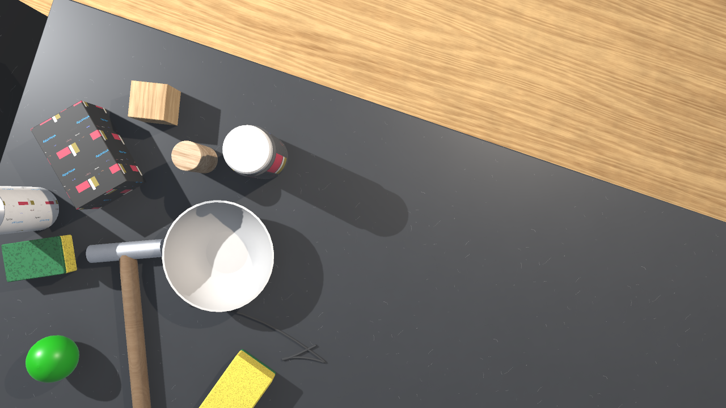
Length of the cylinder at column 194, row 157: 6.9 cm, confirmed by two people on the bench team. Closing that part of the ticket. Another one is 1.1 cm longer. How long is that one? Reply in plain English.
Going by the figure you gave, it's 8 cm.
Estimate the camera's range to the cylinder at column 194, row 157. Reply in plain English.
That's 67.3 cm.
